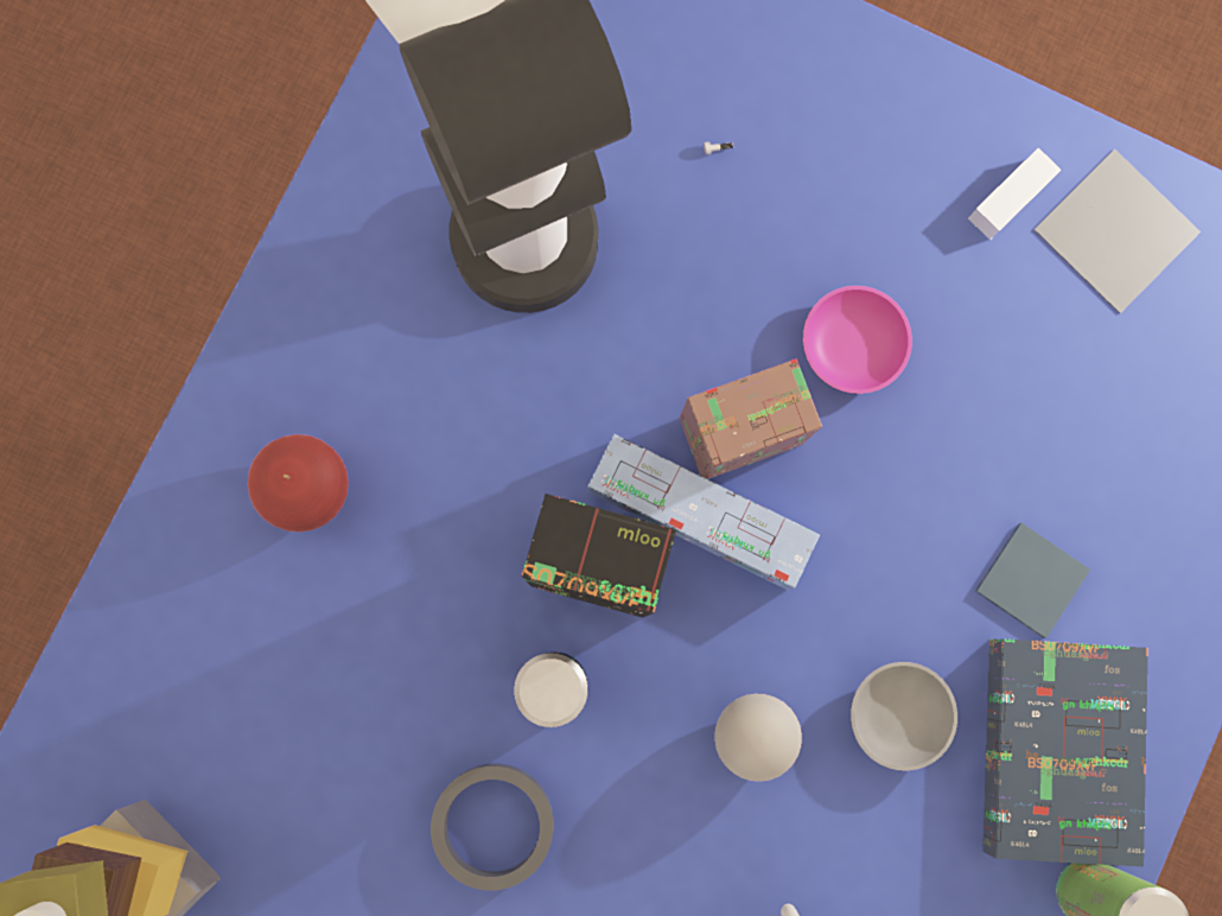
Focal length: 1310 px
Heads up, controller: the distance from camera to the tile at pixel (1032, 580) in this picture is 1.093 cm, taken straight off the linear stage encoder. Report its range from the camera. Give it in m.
It looks closer to 1.093 m, so I'd double-check that 1.093 cm.
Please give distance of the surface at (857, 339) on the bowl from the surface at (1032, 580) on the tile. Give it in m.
0.25 m
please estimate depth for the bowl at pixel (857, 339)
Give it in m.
1.111 m
